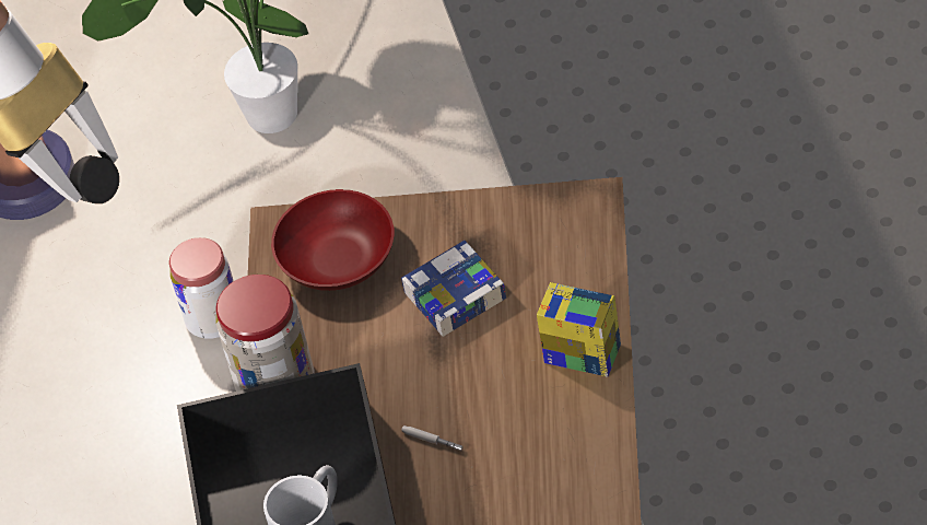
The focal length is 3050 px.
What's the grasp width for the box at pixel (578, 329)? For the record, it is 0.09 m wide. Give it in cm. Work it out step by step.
True size = 9.0 cm (given)
There's nothing to calculate: the width is 9.0 cm.
